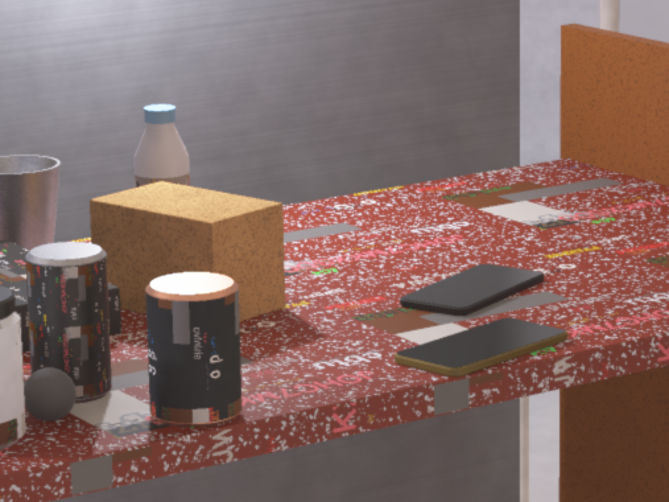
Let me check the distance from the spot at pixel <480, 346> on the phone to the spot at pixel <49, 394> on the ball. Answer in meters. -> ~0.4 metres
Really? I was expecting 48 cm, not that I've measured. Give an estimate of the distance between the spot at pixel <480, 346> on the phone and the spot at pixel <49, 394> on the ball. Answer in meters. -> ~0.4 metres
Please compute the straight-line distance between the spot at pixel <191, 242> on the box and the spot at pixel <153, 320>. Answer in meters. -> ~0.29 metres
